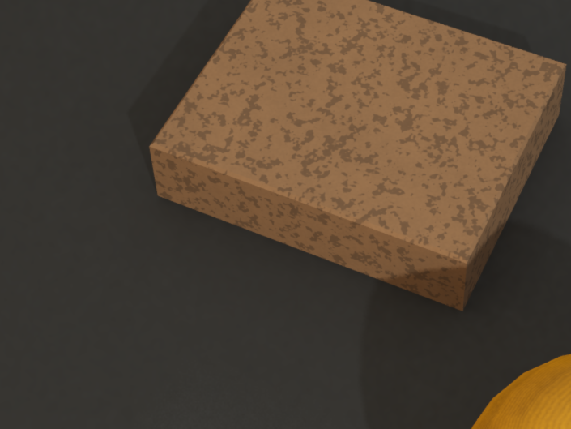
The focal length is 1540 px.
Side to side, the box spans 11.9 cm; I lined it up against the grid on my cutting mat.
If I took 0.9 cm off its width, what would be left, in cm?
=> 11 cm.
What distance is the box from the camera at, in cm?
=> 52.3 cm.
